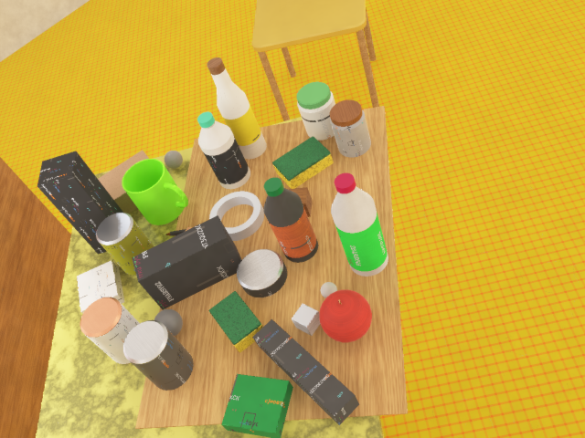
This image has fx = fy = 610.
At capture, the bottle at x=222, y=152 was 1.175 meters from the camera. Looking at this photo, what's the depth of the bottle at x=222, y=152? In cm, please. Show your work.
Depth ~ 117.5 cm (your figure)
Answer: 117.5 cm
